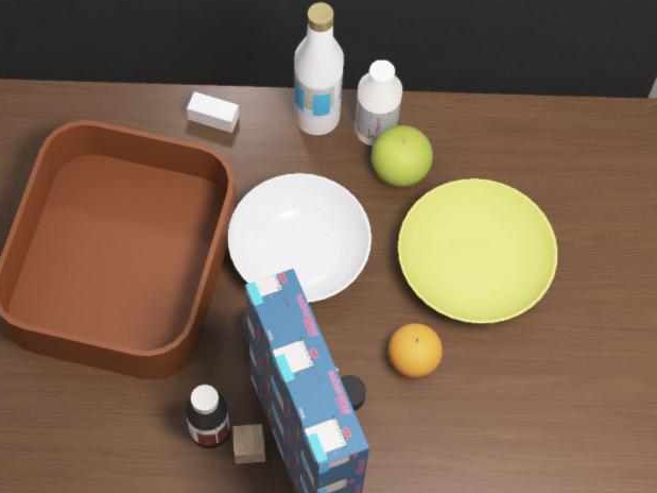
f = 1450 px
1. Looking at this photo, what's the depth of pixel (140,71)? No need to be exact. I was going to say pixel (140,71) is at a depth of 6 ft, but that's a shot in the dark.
8 ft.
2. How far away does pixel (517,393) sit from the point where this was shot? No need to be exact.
6 ft.
